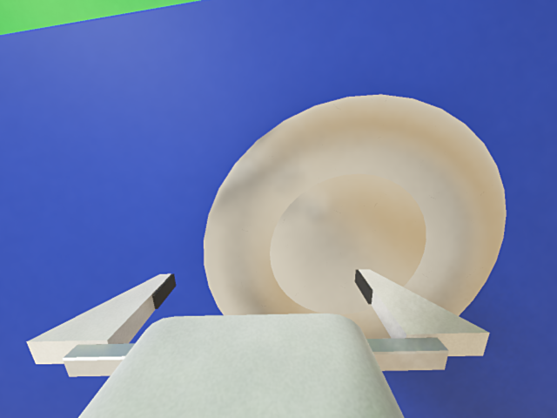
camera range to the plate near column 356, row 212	16.1 centimetres
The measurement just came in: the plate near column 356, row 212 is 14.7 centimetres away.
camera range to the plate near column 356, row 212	14.7 centimetres
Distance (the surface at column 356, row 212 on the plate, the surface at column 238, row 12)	14.1 centimetres
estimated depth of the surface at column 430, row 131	12.1 centimetres
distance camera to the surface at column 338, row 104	11.2 centimetres
